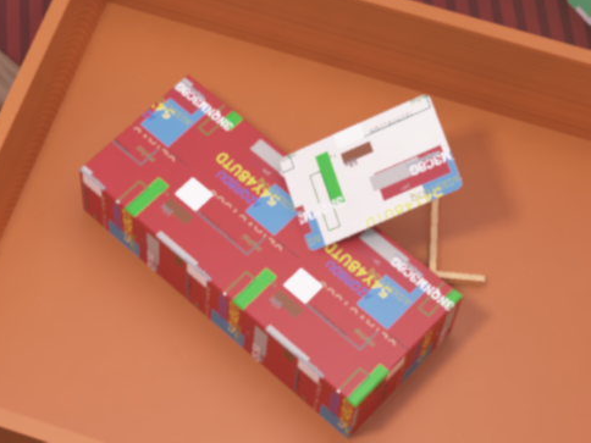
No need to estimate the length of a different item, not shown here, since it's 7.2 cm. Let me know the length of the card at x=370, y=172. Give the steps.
Depth ~ 88.1 cm
Edge pixels: (294, 204), (445, 140)
Size in the image = sqrt((445 - 294)**2 + (204 - 140)**2) = 164 px
Focal length ~ 1720 px
Physical size = depth * size in the image / focal length = 88.1 * 164 / 1720 = 8.4 cm
